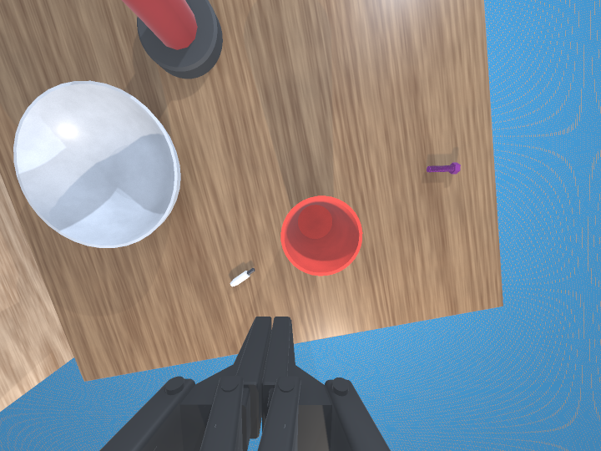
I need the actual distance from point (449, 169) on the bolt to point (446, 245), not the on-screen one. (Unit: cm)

10.3 cm

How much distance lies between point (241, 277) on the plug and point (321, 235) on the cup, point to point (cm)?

12.3 cm

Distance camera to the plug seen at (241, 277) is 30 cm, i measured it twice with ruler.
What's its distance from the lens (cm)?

30 cm

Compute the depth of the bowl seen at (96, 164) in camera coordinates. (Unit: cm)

28.1 cm

